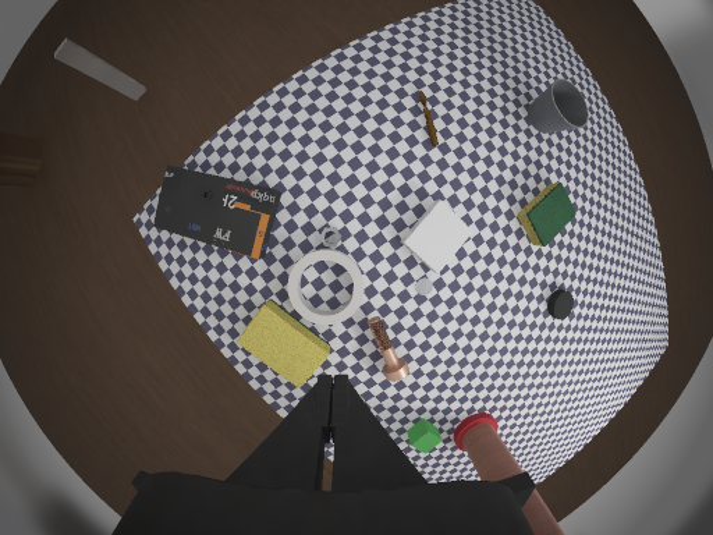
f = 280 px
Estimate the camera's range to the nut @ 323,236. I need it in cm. About 37 centimetres
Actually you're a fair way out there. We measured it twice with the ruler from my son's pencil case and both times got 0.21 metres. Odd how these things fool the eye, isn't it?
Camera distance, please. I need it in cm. 21 centimetres
